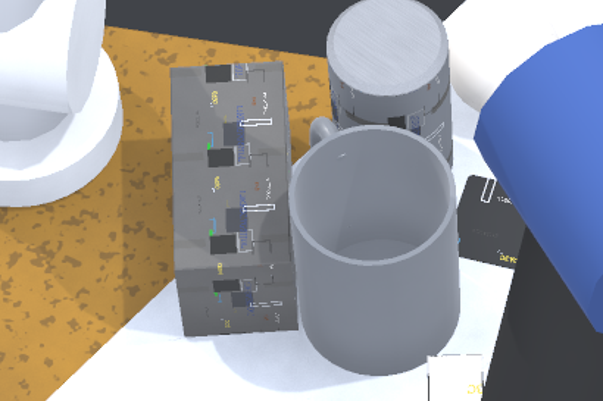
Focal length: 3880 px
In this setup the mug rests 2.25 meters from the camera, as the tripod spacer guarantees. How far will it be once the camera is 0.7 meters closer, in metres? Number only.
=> 1.55
